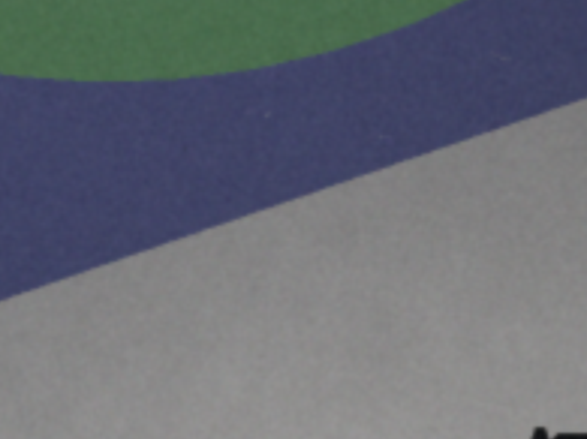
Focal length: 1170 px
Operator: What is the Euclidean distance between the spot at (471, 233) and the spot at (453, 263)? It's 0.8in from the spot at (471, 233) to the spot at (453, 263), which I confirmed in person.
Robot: The Euclidean distance from the spot at (471, 233) to the spot at (453, 263) measures 0.8in.
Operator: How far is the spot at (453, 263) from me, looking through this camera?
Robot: The spot at (453, 263) is at a depth of 26.5in.
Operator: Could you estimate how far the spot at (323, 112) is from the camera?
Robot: The range from the camera to the spot at (323, 112) is 13.1in.
